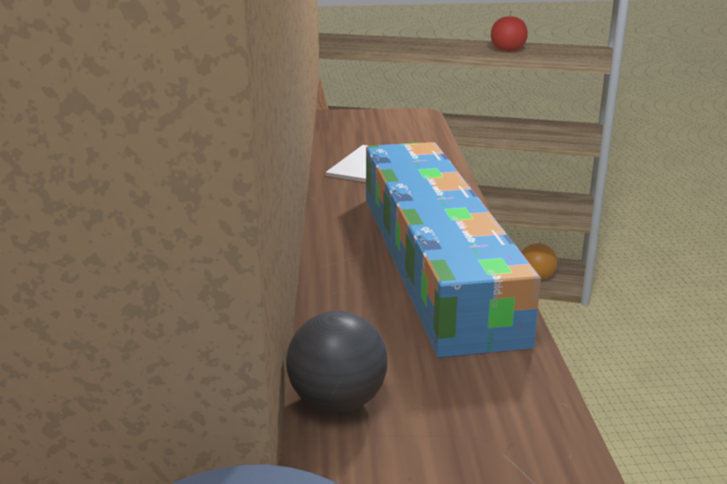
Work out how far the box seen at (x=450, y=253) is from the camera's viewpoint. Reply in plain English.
In camera coordinates, the box seen at (x=450, y=253) has a depth of 37.8 cm.
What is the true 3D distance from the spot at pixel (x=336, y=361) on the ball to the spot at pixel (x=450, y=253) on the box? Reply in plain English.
The spot at pixel (x=336, y=361) on the ball and the spot at pixel (x=450, y=253) on the box are 9.3 cm apart.
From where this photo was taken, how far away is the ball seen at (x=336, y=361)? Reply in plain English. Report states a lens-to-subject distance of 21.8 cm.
Along the camera's viewing axis, the ball seen at (x=336, y=361) is 21.8 cm out.
